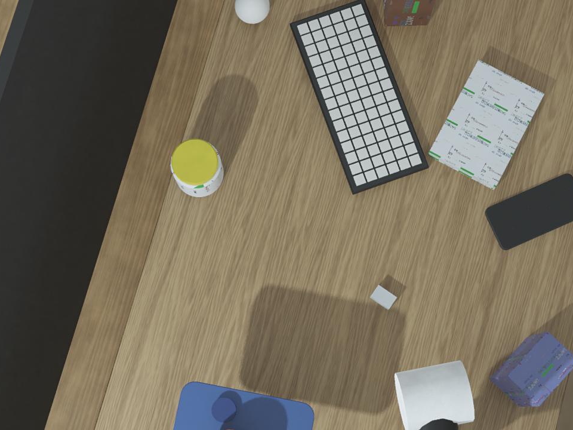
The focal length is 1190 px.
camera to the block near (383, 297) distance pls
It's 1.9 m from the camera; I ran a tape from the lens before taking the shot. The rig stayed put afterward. 1.9 m from the camera.
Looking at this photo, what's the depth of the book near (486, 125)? 1.94 m.
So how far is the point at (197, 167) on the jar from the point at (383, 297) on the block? 0.36 m
